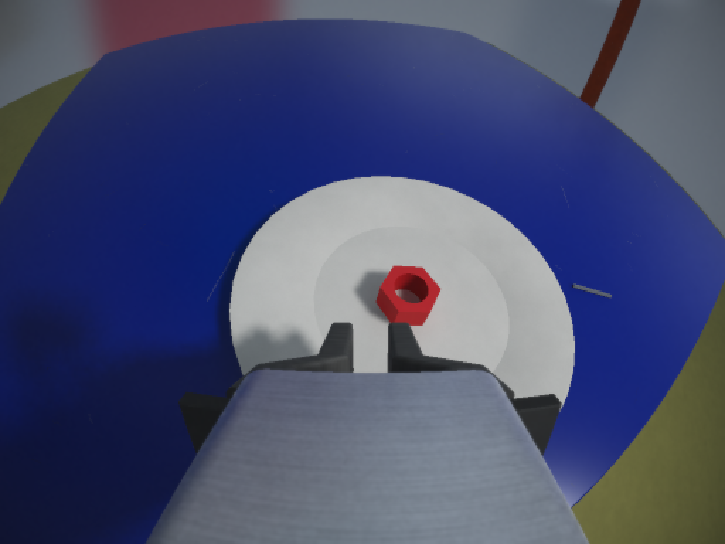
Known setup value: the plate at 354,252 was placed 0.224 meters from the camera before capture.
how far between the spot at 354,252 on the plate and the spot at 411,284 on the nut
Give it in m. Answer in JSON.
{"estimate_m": 0.045}
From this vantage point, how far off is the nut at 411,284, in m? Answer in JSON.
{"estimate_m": 0.205}
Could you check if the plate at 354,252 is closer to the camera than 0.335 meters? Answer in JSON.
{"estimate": true}
